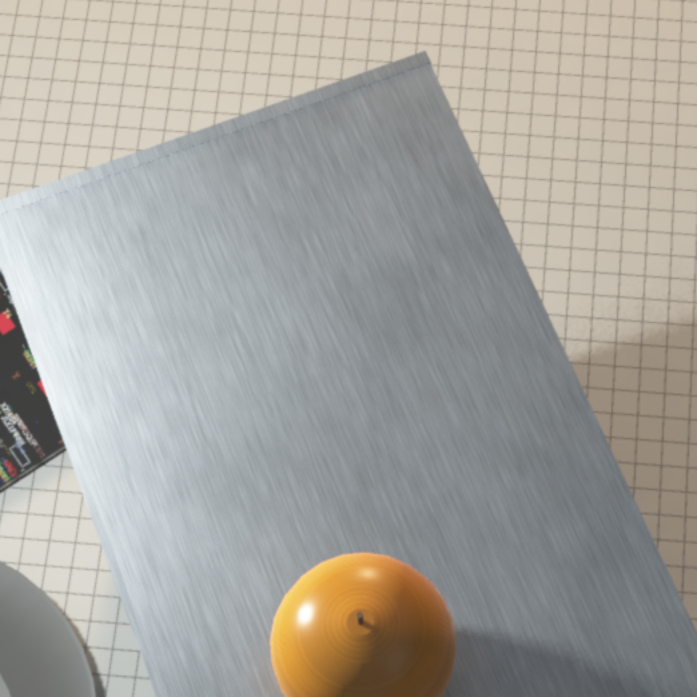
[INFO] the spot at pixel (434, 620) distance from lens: 0.816 m.
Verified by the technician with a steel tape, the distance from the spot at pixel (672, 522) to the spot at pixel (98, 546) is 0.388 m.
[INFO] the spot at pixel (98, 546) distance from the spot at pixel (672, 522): 0.388 m.
